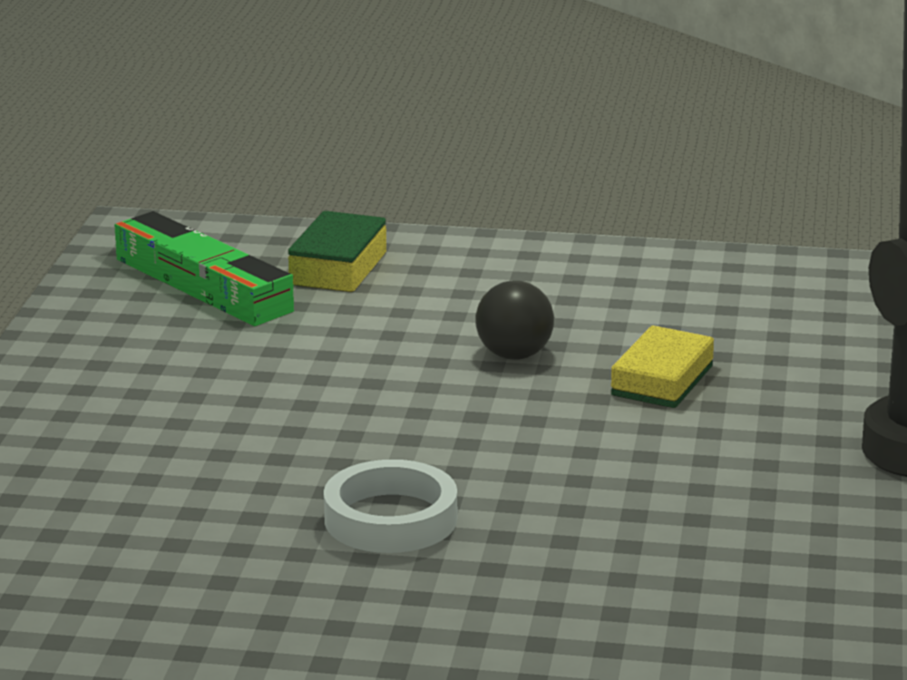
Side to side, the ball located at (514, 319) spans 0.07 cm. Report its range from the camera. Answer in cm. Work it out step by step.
0.07 cm can't be right, so I'll go by the picture.
True span ≈ 6.5 cm
Endpoints: (487, 347), (542, 292)
Span in the image = sqrt((542 - 487)^2 + (347 - 292)^2) = 78 px
Focal length ≈ 2530 px
Depth = focal length * true span / span in the image = 2530 * 6.5 / 78 = 210.8 cm
